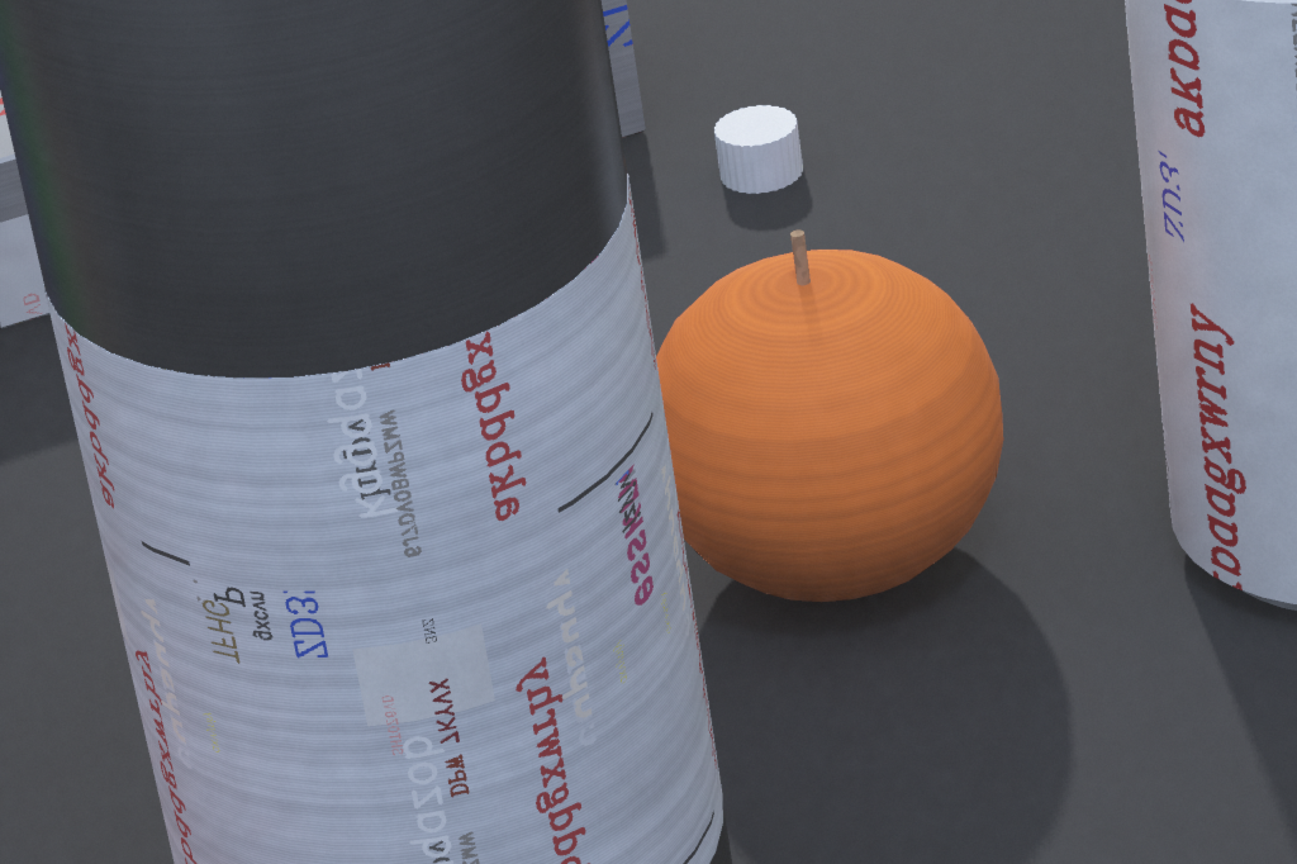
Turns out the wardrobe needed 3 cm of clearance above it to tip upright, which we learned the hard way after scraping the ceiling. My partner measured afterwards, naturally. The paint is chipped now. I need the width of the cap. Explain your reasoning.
Distance ≈ 103.7 cm
Endpoints: (717, 155), (800, 143)
Size in pixels = √((800 - 717)² + (155 - 143)²) = 84 px
Focal length ≈ 4890 px
Physical size = distance × size in pixels / focal length = 103.7 × 84 / 4890 = 1.8 cm
